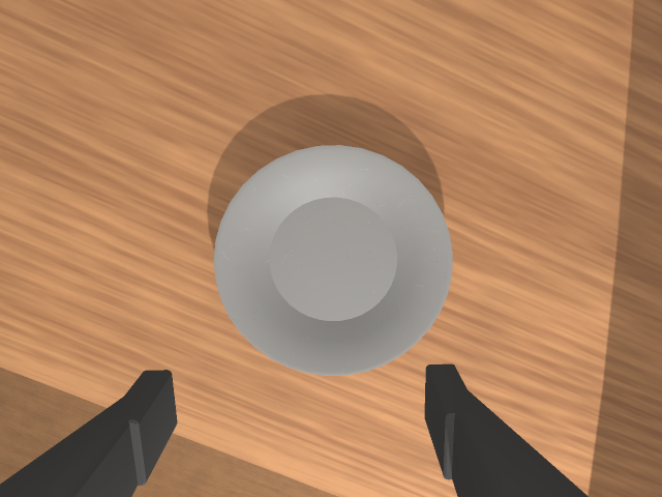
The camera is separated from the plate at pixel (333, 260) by 32.8 centimetres.
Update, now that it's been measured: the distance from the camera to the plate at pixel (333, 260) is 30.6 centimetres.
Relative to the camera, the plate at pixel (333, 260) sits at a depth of 30.6 centimetres.
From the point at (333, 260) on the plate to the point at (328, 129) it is 8.1 centimetres.
